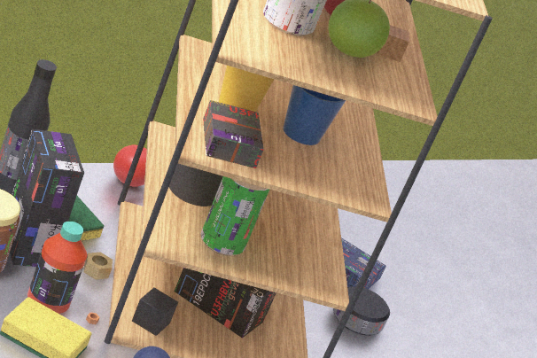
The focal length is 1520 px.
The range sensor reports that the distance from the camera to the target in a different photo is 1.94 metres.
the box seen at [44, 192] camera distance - 2.17 metres
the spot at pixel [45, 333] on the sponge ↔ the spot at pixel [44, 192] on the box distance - 0.21 metres
